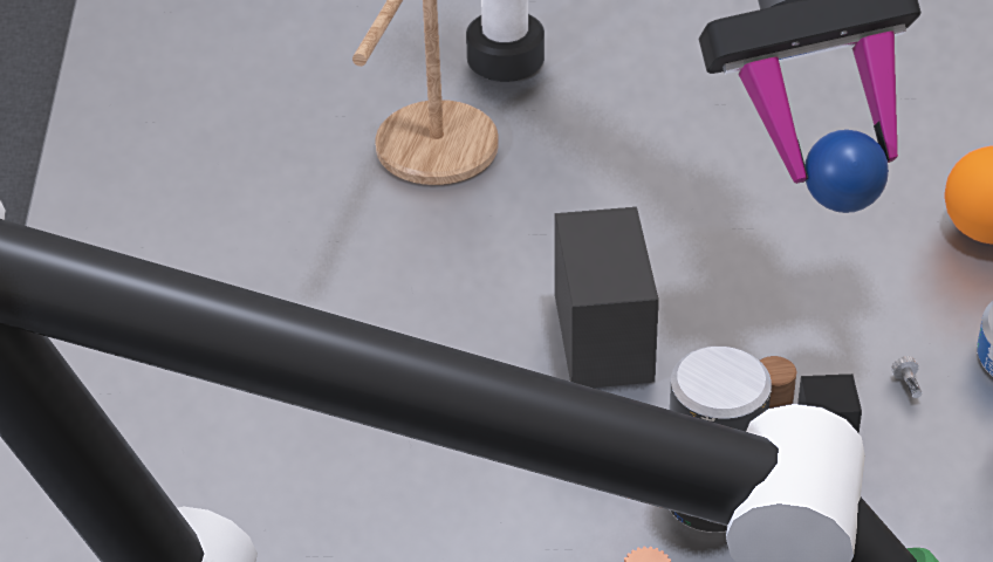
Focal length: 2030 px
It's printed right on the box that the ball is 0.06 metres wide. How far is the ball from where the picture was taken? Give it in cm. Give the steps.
Real size = 6.0 cm (from the question)
Opposite edges: (807, 171), (888, 171)
Size in pixels = 888 − 807 = 81 px
Depth = focal length × real size / size in pixels = 2030 × 6.0 / 81 = 150.4 cm
